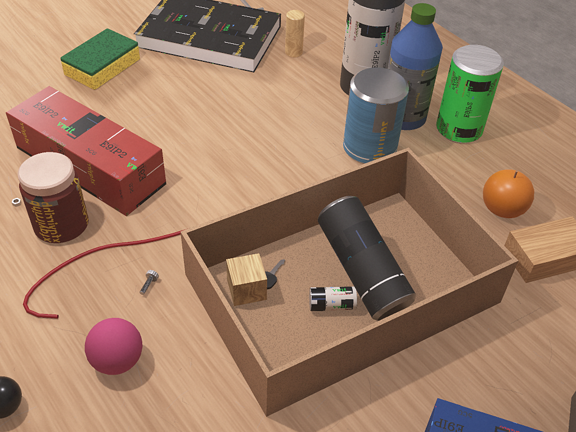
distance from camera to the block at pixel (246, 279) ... 76.5 centimeters
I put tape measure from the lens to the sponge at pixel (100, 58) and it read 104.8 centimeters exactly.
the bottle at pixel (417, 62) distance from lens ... 92.7 centimeters
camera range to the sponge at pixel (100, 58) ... 104.8 centimeters
